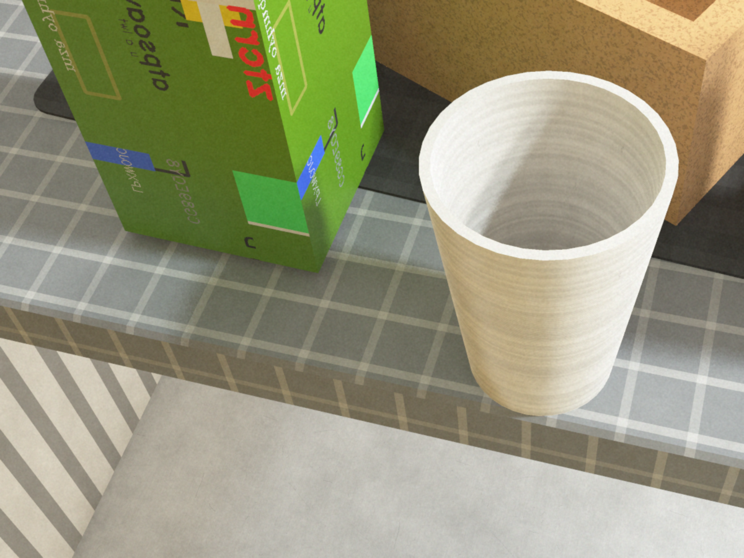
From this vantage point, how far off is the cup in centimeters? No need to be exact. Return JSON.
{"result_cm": 33}
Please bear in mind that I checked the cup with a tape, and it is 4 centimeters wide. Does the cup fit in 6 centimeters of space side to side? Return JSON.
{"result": true}
